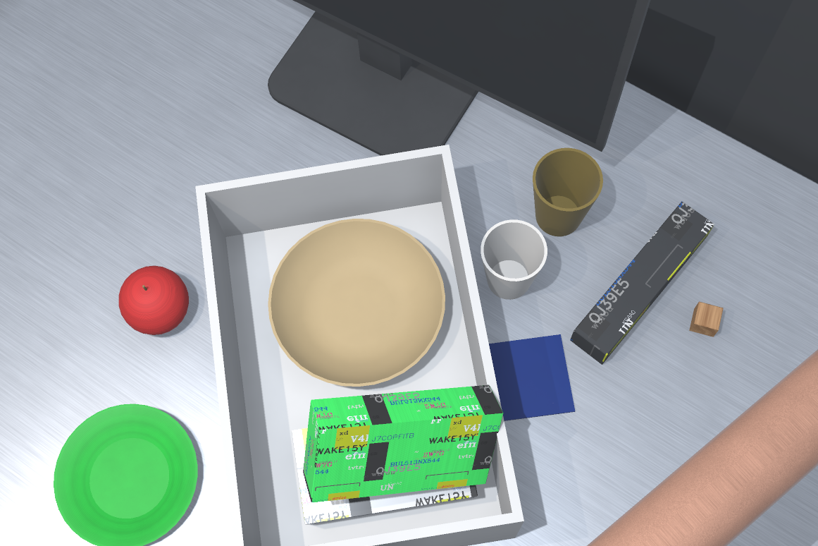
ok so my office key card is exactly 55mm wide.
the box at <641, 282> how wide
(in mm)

42 mm

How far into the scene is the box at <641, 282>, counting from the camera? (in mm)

1141 mm

